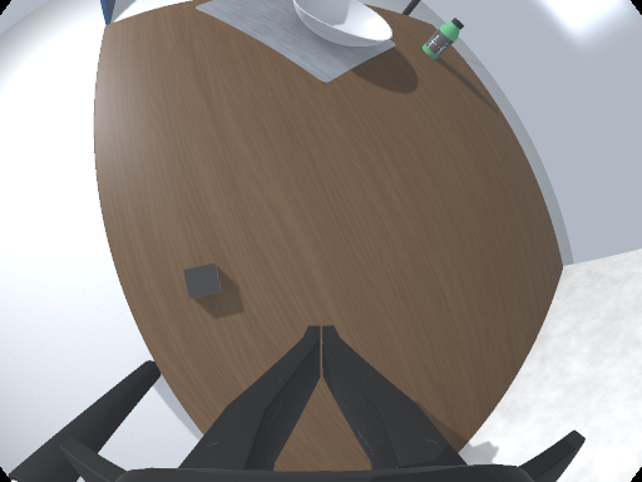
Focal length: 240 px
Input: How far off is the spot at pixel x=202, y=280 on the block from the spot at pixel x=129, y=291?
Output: 78 millimetres.
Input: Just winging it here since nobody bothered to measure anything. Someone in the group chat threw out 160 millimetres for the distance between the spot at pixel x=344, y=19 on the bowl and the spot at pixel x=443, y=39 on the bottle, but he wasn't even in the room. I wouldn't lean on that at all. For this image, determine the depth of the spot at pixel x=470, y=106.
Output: 449 millimetres.
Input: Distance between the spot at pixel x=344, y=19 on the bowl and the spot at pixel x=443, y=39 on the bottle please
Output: 249 millimetres.
